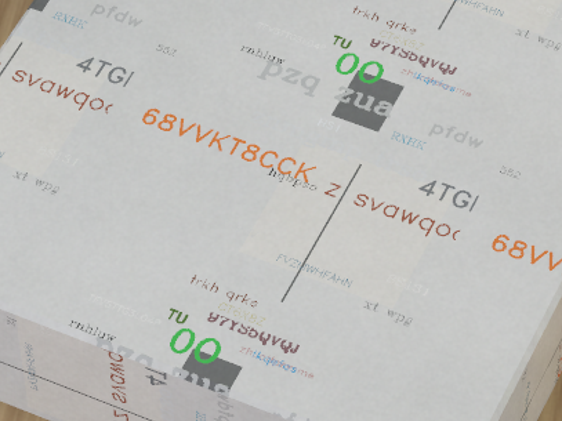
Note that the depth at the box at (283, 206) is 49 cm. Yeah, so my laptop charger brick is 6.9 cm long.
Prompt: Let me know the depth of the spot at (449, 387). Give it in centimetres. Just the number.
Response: 46.8

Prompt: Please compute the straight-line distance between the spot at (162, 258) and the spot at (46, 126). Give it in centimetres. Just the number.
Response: 3.4

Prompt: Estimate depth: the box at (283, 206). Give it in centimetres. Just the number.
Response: 49

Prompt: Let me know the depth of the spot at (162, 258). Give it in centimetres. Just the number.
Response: 48.4

